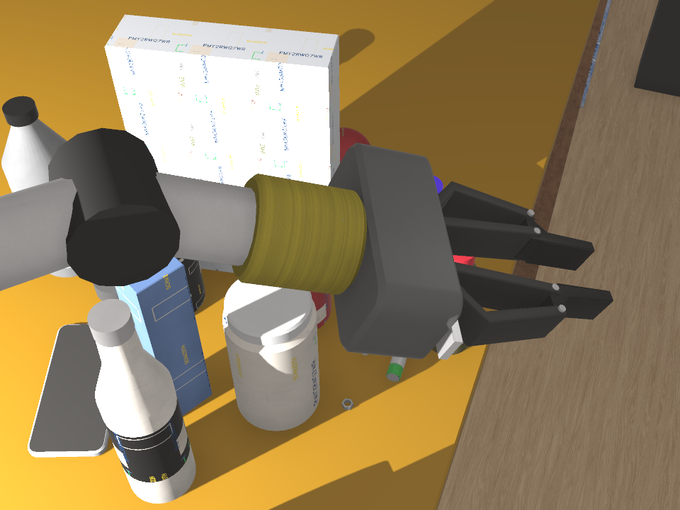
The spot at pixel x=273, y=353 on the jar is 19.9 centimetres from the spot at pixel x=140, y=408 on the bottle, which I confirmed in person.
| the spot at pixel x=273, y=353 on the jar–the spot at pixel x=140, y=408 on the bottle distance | 19.9 centimetres |
